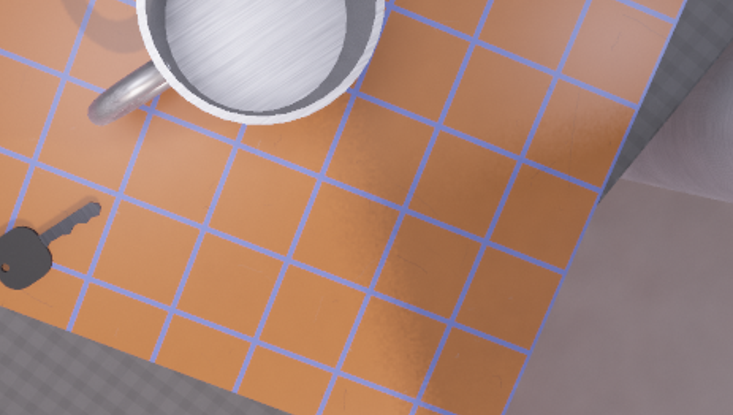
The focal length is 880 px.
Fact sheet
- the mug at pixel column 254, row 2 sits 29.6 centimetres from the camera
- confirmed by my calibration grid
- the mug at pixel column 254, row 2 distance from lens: 29.6 centimetres
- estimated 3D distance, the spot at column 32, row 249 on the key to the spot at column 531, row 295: 17.8 centimetres
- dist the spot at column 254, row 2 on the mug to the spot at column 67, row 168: 8.6 centimetres
